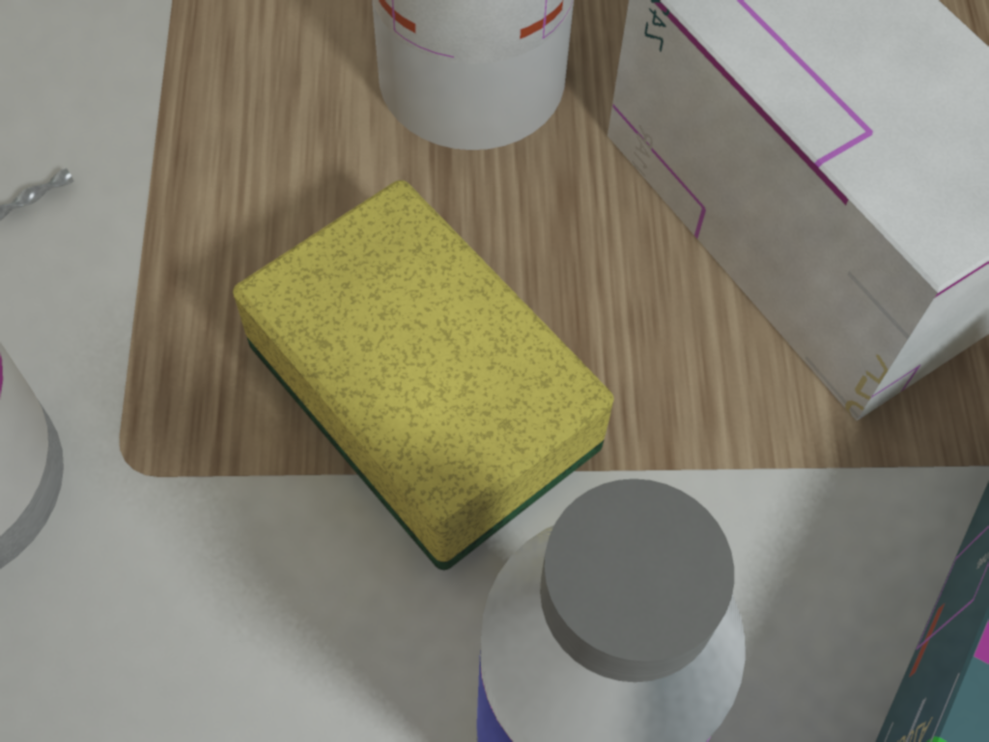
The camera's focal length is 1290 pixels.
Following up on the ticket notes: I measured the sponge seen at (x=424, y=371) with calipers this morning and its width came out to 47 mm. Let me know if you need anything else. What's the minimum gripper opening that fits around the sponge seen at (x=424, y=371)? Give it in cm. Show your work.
Physical size ≈ 4.7 cm (your figure)
Answer: 4.7 cm
